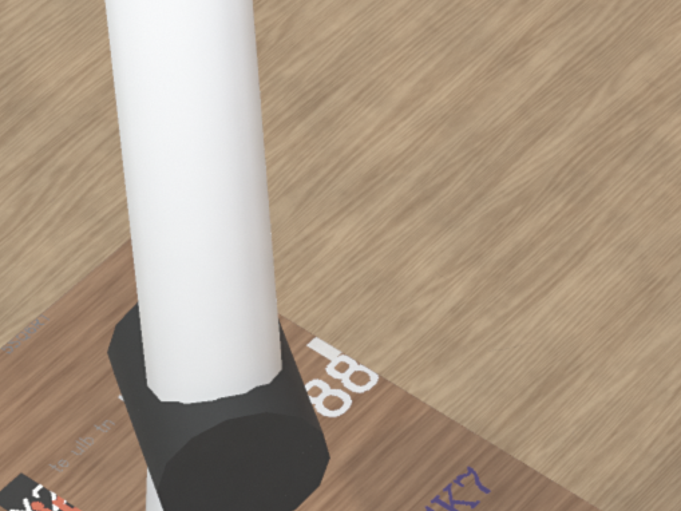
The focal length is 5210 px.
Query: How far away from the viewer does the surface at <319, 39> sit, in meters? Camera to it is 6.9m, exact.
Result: 6.9m
